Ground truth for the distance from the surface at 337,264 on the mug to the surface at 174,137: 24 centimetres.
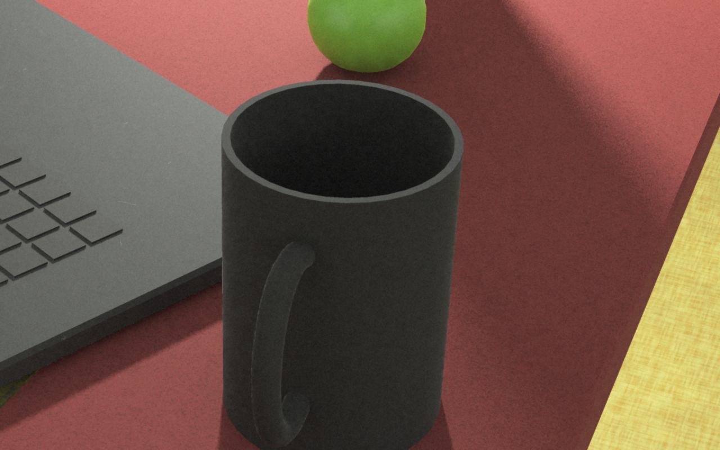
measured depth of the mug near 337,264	54 centimetres.
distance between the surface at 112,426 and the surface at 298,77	29 centimetres.
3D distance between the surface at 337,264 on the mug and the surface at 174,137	24 centimetres.
